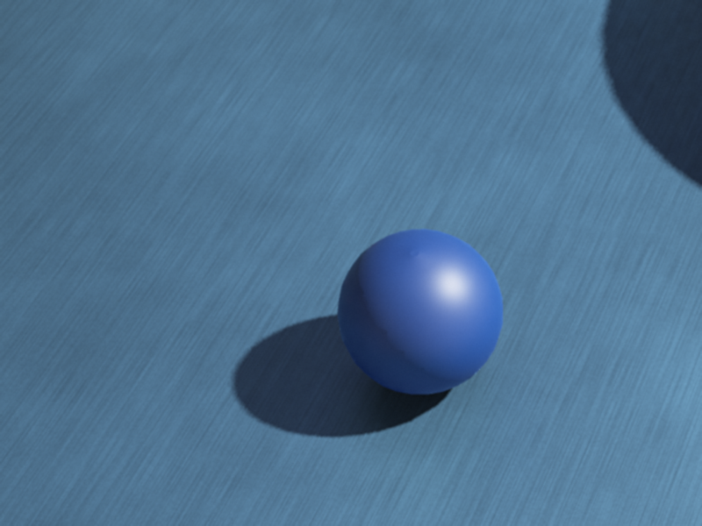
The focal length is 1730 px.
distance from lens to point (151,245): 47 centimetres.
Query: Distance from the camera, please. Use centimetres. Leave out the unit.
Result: 47
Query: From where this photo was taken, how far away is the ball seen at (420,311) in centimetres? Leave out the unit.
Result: 39.6
